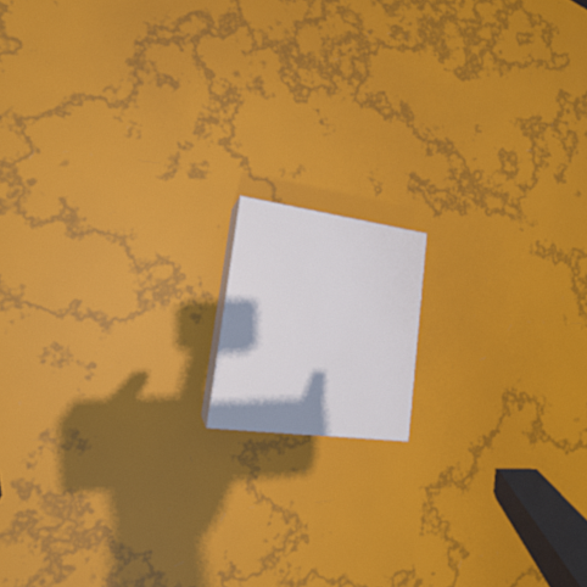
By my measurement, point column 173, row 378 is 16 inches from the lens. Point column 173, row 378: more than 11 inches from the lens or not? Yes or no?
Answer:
Yes
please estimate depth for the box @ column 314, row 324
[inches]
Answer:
15 inches
